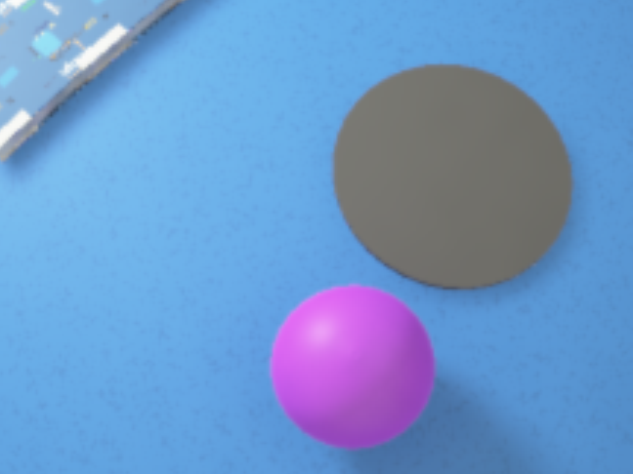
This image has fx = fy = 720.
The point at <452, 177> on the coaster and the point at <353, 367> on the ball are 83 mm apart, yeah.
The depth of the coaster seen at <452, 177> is 223 mm.
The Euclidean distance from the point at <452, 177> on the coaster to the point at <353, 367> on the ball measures 83 mm.
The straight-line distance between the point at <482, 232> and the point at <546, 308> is 31 mm.
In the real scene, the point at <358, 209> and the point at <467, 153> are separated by 40 mm, point to point.
